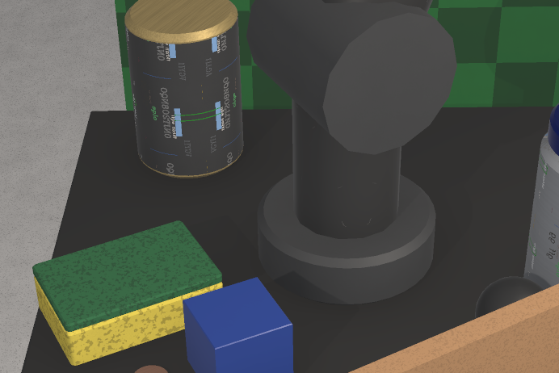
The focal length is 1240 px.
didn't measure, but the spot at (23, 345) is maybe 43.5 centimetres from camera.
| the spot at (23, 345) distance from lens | 203.3 centimetres |
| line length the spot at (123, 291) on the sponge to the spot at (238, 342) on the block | 9 centimetres |
